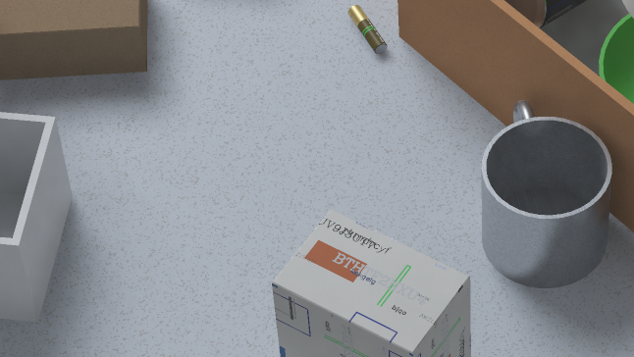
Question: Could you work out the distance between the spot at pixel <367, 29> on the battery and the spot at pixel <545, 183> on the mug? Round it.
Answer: 0.2 m

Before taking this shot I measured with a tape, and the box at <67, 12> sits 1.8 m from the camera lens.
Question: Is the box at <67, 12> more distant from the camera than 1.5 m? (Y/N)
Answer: Y

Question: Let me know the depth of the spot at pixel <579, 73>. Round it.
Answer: 1.6 m

